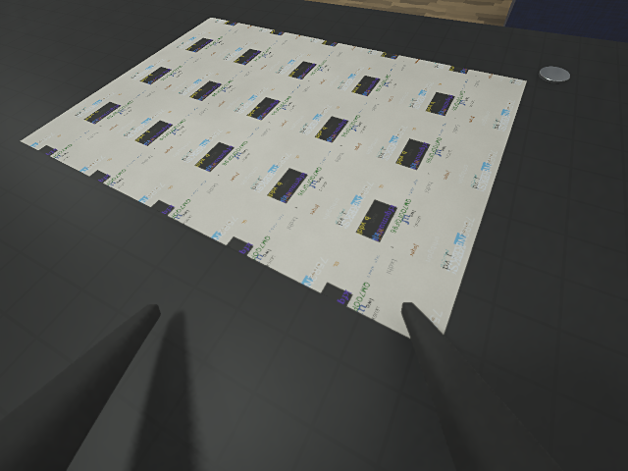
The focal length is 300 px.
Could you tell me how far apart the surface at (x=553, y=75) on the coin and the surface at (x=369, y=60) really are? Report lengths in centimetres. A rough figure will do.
13
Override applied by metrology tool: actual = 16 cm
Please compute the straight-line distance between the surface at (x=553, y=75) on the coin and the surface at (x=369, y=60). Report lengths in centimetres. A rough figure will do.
16
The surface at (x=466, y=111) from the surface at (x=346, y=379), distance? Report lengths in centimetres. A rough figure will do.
22
